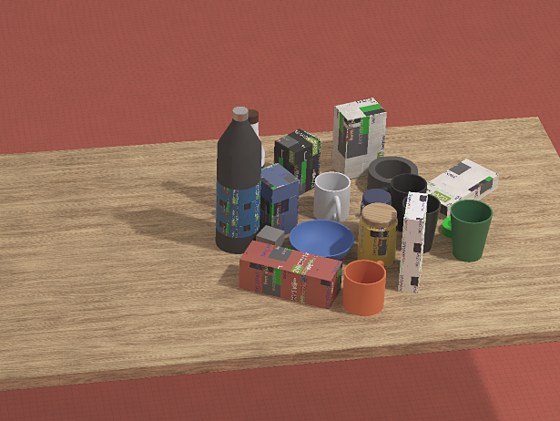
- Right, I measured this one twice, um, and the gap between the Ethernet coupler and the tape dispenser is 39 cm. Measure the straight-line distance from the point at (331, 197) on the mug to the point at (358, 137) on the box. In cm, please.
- 18 cm
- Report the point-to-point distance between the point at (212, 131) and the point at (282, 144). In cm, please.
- 149 cm
